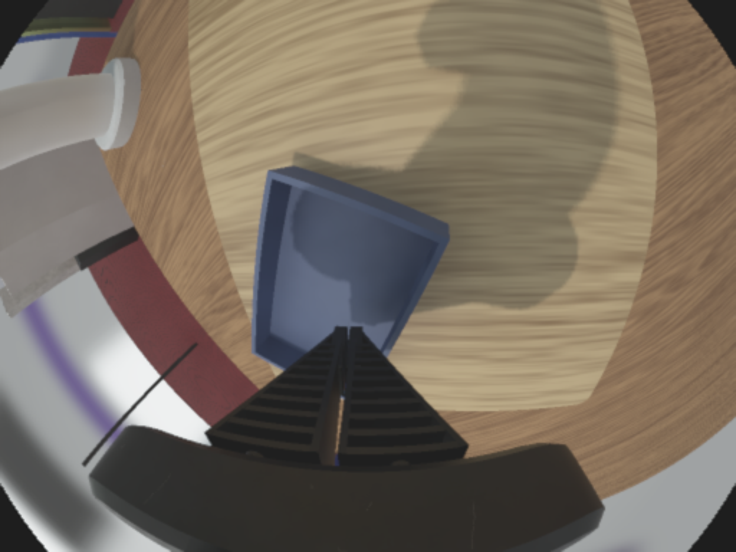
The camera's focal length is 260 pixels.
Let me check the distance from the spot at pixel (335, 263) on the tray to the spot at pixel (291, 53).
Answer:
Just about 4.6 inches.
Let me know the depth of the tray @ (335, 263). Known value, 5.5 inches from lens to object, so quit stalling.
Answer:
5.5 inches from the camera.
